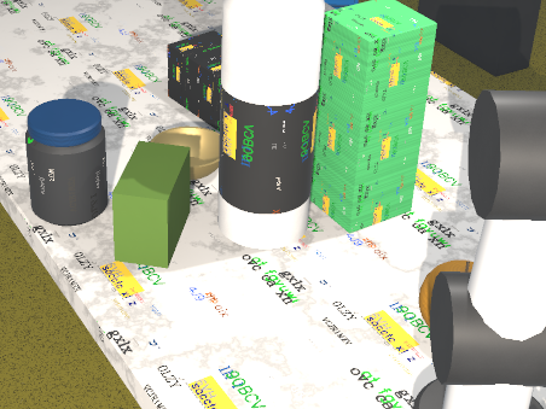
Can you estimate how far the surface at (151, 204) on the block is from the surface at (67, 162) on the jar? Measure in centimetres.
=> 9.8 cm.
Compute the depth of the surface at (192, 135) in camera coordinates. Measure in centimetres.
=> 113.9 cm.
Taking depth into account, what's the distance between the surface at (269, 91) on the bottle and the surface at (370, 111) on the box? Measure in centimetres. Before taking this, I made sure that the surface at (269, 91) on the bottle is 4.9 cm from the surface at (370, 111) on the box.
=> 4.9 cm.
